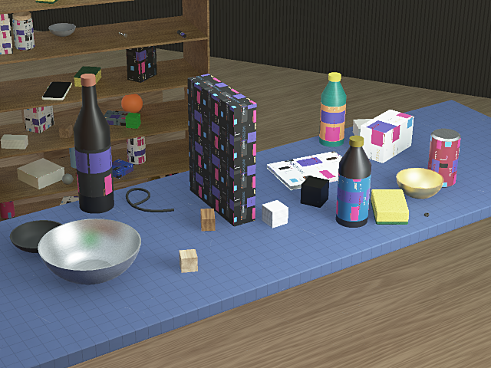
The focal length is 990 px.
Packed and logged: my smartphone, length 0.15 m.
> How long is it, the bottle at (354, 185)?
0.2 m
